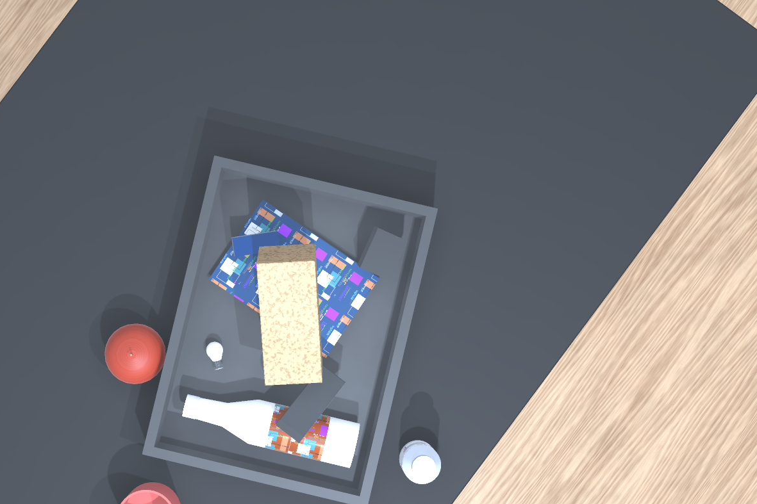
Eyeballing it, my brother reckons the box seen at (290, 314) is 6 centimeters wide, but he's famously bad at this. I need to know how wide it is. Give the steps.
Distance ≈ 186.1 cm
Edges: (260, 316), (319, 312)
Size in pixels = √((319 − 260)² + (316 − 312)²) = 59 px
Focal length ≈ 1490 px
Actual size = distance × size in pixels ÷ focal length = 186.1 × 59 ÷ 1490 = 7.4 cm
